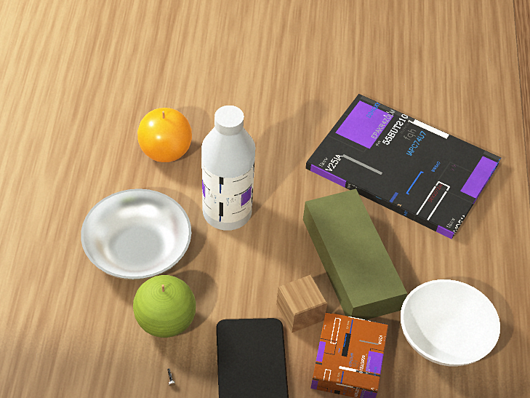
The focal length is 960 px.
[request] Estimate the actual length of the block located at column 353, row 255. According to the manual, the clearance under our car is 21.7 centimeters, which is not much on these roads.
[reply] around 15.3 centimeters
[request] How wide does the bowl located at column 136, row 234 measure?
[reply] around 12.3 centimeters
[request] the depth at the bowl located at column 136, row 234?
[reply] around 110.5 centimeters
